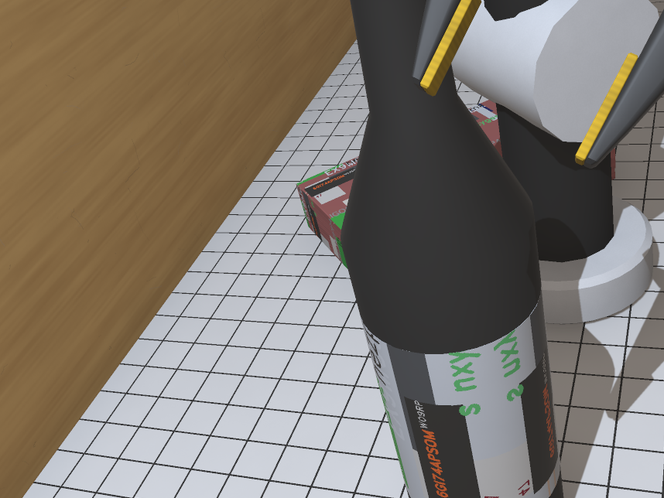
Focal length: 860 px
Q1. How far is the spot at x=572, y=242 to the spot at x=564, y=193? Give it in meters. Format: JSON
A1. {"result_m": 0.037}

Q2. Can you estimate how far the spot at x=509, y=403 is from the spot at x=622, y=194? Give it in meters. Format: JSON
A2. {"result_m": 0.344}

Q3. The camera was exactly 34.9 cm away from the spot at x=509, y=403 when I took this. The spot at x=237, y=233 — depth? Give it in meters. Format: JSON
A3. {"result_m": 0.719}

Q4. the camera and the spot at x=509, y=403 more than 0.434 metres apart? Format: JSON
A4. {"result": false}

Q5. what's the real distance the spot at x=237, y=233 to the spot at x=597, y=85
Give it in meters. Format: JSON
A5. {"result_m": 0.348}

